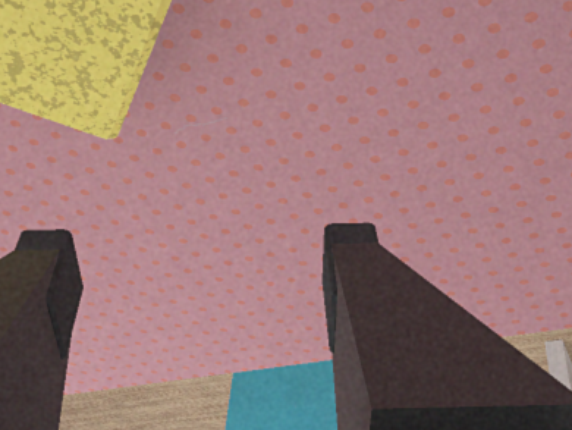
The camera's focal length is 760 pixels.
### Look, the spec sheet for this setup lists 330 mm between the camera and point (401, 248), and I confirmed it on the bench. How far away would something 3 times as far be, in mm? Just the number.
990

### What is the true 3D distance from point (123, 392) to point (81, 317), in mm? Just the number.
2302

